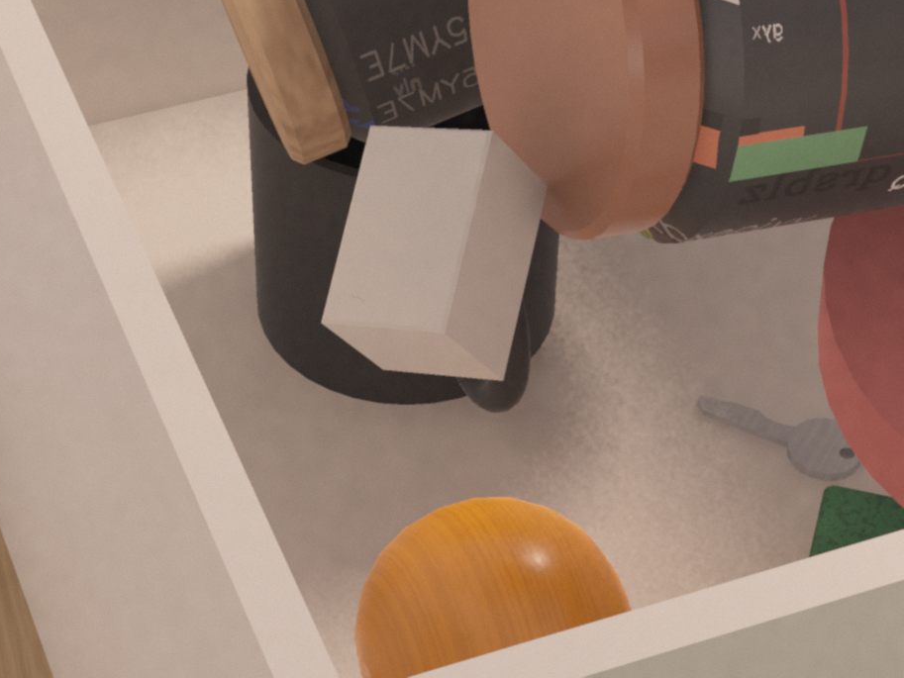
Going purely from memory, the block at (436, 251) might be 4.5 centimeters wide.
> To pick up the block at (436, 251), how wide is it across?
about 3.6 centimeters
